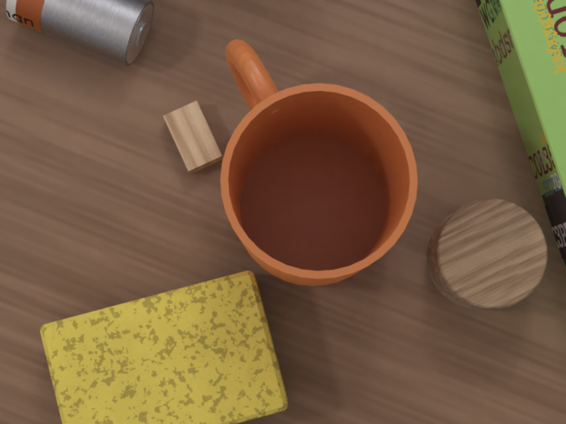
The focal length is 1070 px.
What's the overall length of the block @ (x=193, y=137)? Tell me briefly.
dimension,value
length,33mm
It's 33mm long.
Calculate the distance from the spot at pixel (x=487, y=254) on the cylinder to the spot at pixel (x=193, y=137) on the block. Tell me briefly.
It comes to 160mm.
